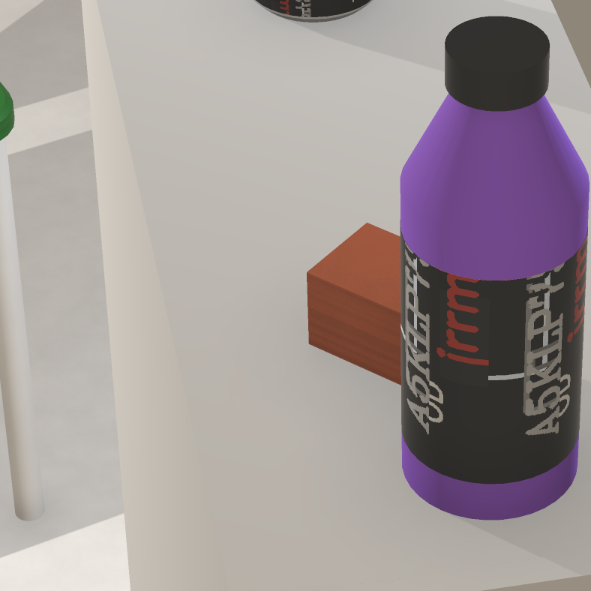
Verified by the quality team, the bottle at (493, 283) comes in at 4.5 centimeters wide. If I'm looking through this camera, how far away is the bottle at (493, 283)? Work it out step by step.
Real size = 4.5 cm (as stated)
Endpoints: (400, 268), (586, 268)
Size in the image = 586 - 400 = 186 px
Focal length: about 2950 px
Distance = focal length * real size / size in the image = 2950 * 4.5 / 186 = 71.4 cm
